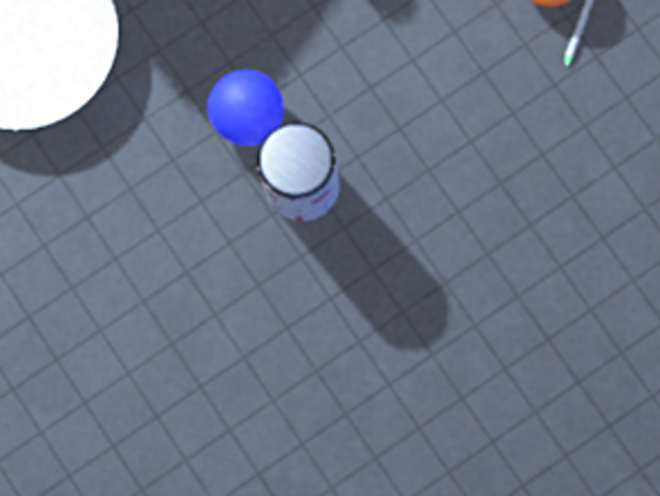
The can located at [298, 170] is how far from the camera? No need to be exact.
1.7 m
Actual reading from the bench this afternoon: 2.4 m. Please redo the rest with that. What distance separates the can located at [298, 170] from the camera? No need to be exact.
2.4 m
